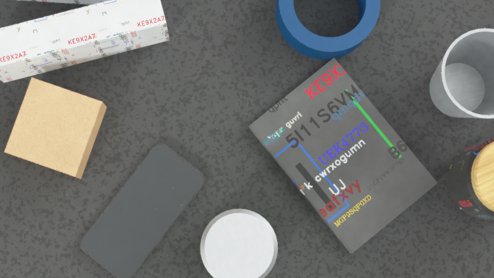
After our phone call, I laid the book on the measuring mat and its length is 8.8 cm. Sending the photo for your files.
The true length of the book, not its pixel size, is 8.8 cm.
